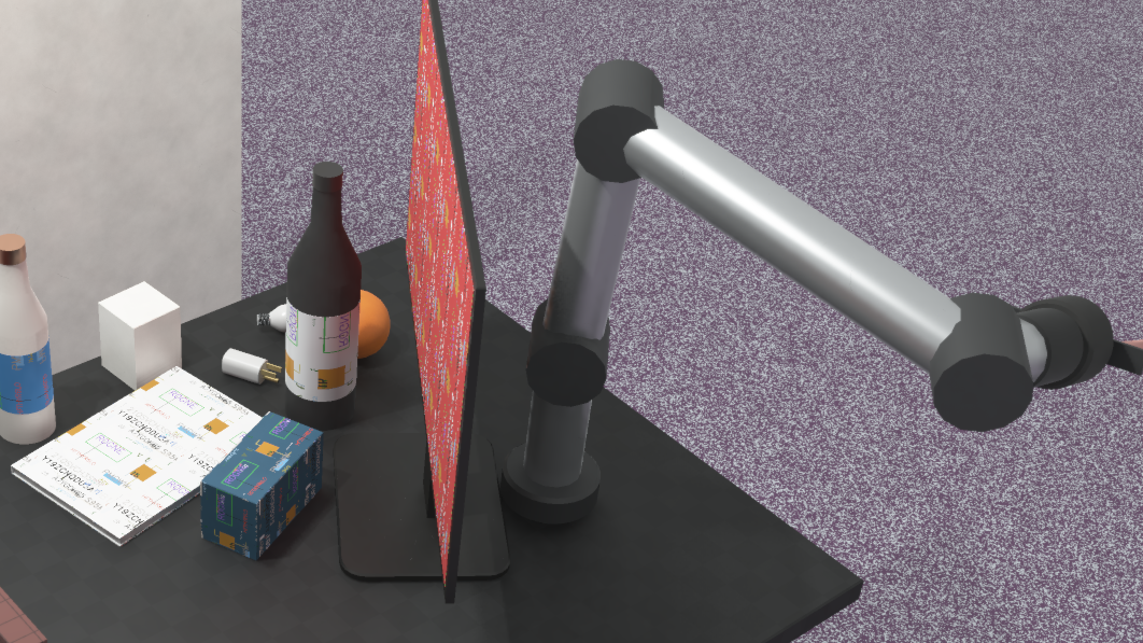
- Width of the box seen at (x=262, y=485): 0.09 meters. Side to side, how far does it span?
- 0.09 meters
